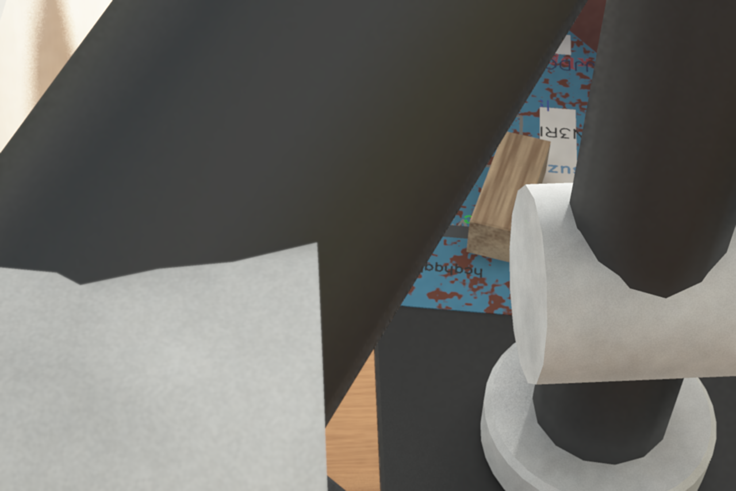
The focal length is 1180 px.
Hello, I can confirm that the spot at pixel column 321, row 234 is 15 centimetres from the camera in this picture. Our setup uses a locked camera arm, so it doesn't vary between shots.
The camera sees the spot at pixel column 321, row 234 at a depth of 15 centimetres.
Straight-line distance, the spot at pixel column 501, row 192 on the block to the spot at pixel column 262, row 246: 49 centimetres.
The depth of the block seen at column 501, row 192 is 62 centimetres.
